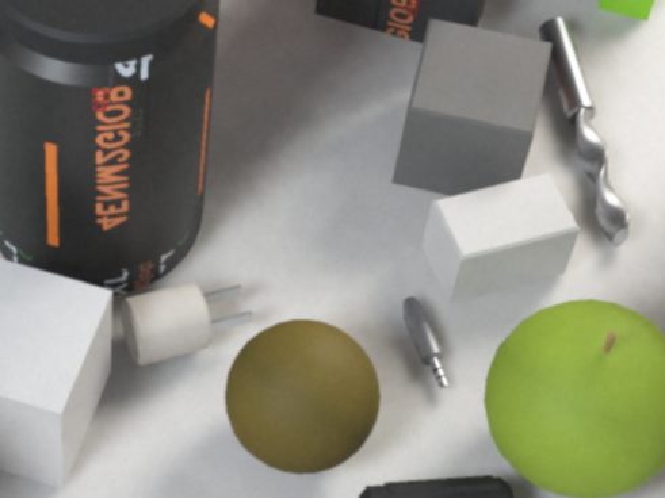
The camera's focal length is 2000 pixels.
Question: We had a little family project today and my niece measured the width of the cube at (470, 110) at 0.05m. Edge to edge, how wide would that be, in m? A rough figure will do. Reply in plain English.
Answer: 0.05m wide.

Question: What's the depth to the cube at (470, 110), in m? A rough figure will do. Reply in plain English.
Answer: Depth: 0.8m.

